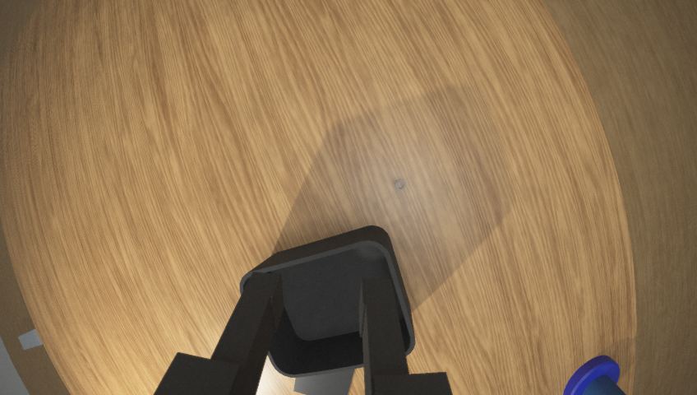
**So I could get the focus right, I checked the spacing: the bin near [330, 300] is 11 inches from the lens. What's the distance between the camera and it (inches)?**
11

